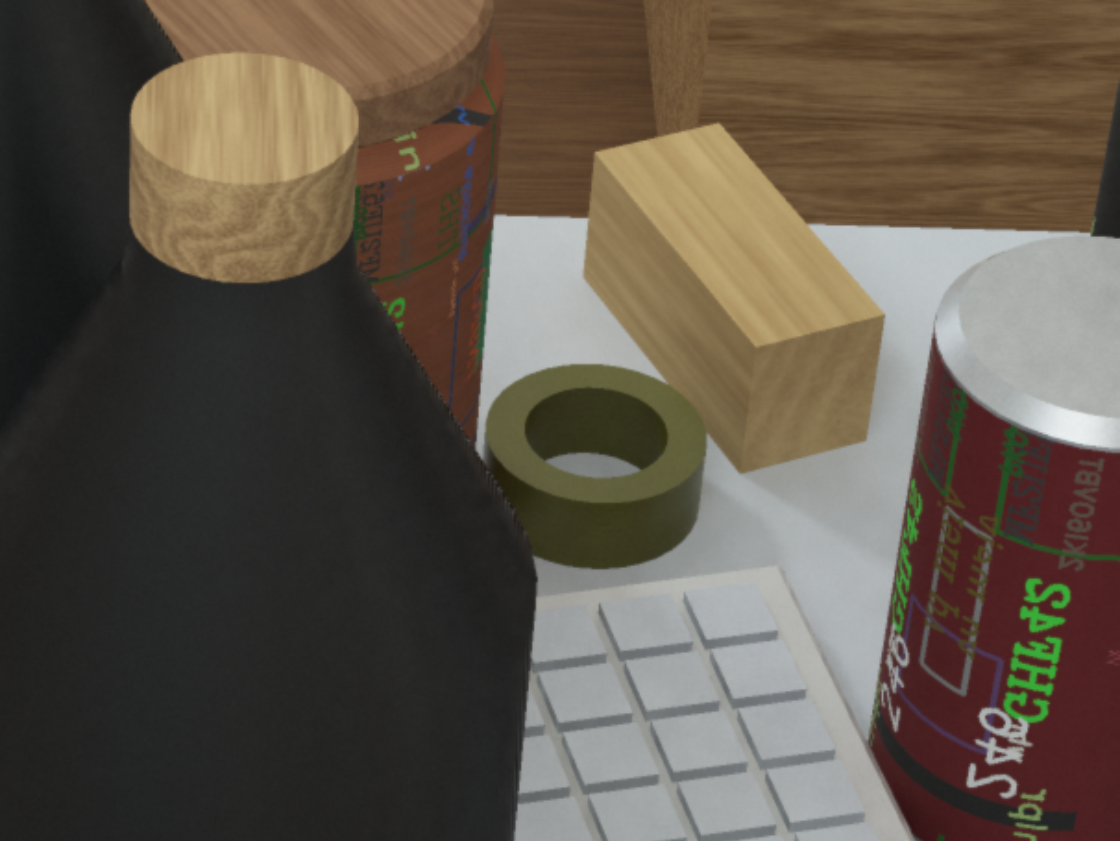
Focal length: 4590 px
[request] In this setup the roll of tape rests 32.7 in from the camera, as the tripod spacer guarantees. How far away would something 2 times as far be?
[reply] 65.4 in
